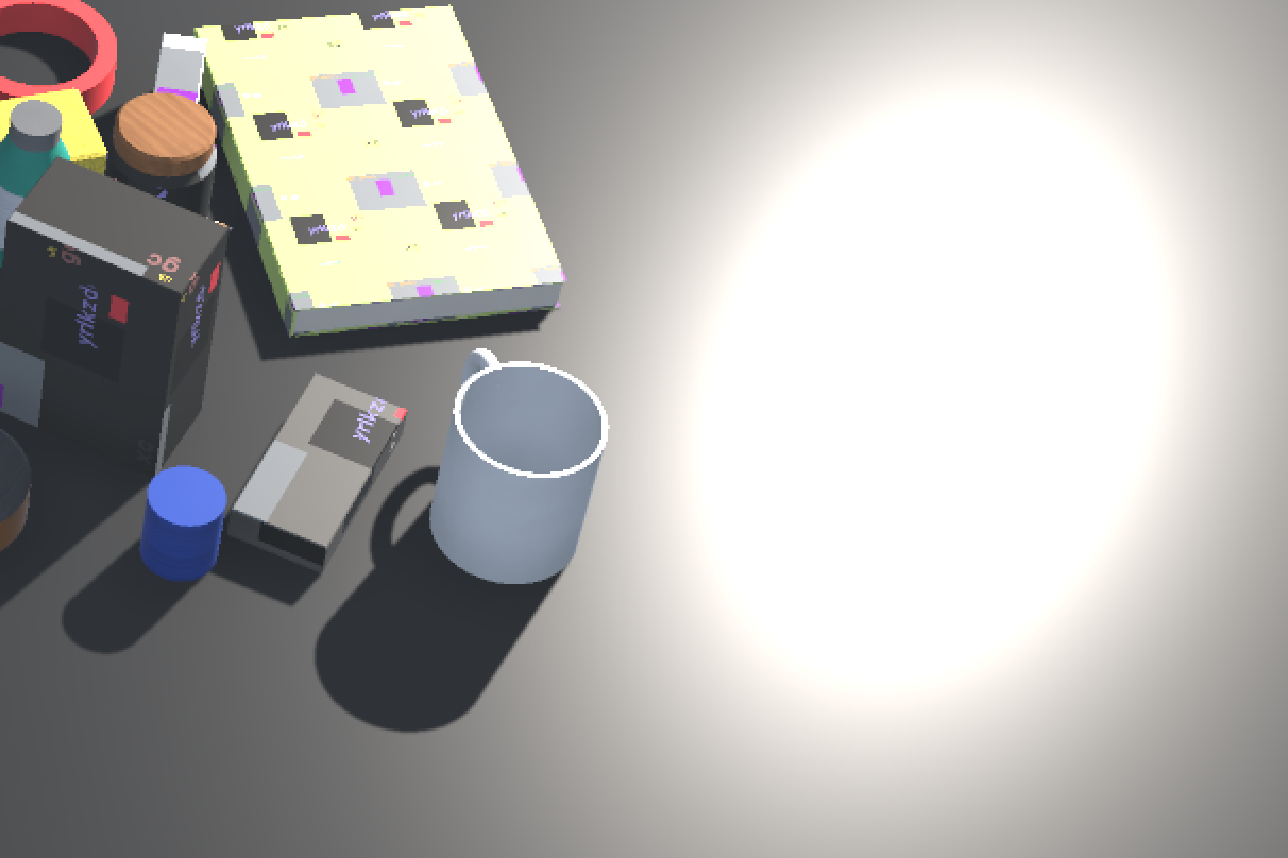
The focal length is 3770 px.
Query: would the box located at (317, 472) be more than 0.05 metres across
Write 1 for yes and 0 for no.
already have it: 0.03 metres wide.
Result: 0
